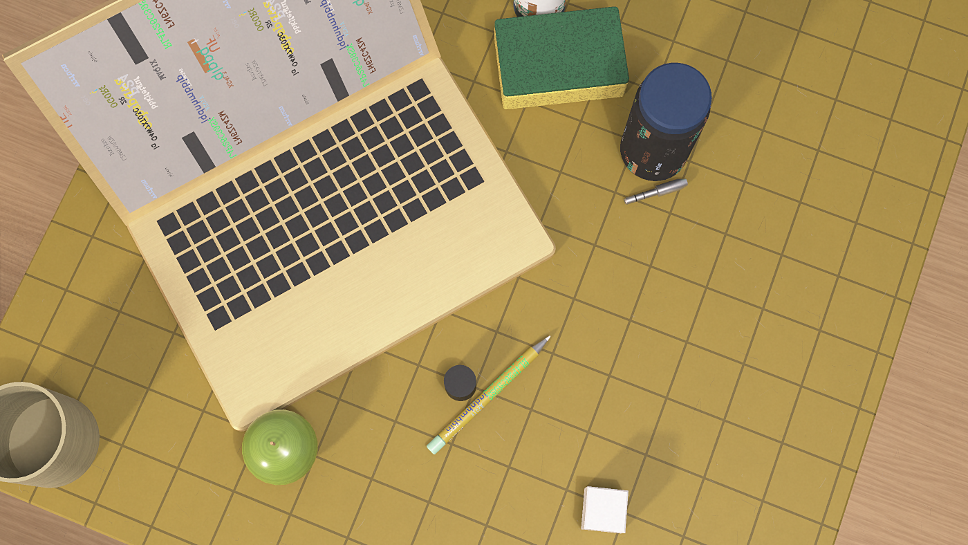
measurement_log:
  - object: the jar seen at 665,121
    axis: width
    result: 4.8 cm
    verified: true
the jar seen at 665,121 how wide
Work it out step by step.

True size = 4.8 cm (as stated)
No estimate is needed, so the answer is 4.8 cm.
